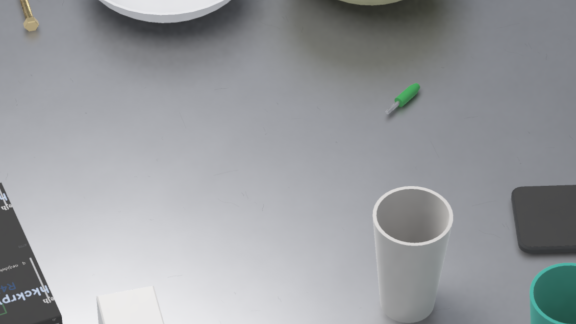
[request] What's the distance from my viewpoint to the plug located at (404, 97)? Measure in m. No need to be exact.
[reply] Approximately 2.2 m
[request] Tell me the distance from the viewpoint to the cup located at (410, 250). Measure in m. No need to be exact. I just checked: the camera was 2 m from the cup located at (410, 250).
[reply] 2 m
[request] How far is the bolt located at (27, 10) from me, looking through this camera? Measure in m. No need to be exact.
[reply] Approximately 2.3 m
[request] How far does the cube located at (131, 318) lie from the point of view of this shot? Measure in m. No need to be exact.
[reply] Approximately 2 m
